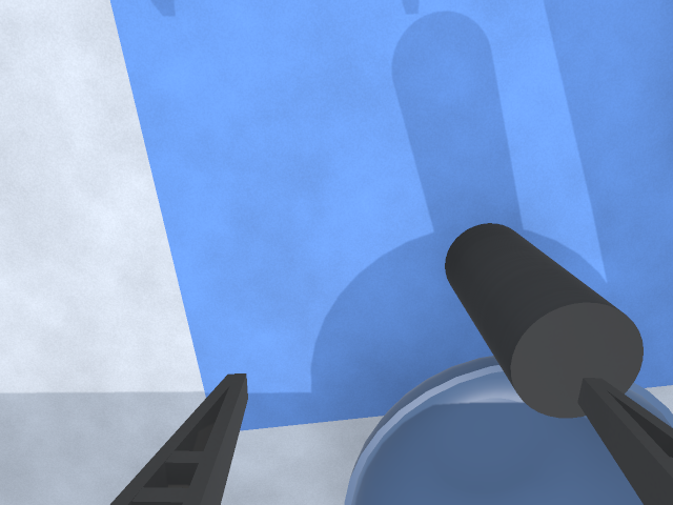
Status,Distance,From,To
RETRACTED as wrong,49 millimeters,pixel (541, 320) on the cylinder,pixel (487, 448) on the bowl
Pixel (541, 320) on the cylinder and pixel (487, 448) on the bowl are 137 millimeters apart.
